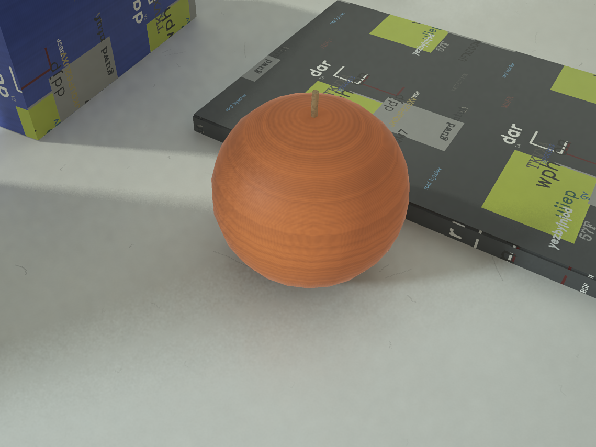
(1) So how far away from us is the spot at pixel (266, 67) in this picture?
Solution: Approximately 14.5 inches.
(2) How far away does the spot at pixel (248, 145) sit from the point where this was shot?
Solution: 9 inches.
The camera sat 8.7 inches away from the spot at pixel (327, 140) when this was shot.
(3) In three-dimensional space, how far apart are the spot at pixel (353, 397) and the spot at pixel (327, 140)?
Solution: 3.7 inches
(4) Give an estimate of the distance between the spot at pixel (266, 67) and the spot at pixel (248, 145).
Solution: It comes to 6.1 inches.
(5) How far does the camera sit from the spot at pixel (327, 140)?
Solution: Depth: 8.7 inches.
